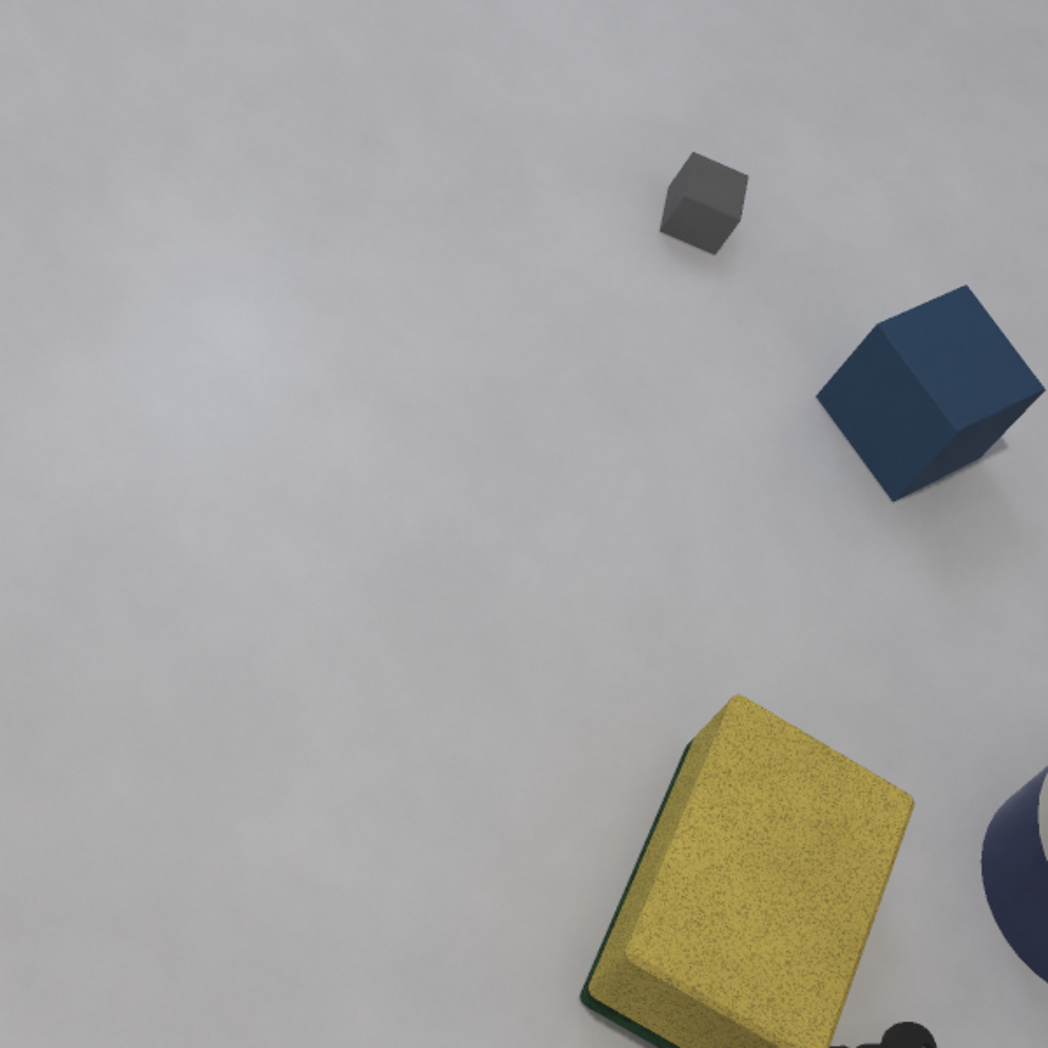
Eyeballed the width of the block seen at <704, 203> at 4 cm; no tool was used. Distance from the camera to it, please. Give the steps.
Real size ≈ 3.0 cm
Edges: (670, 188), (739, 218)
Size in the image = √((739 - 670)² + (218 - 188)²) = 75 px
Focal length ≈ 2820 px
Depth = focal length × real size / size in the image = 2820 × 3.0 / 75 = 112.8 cm
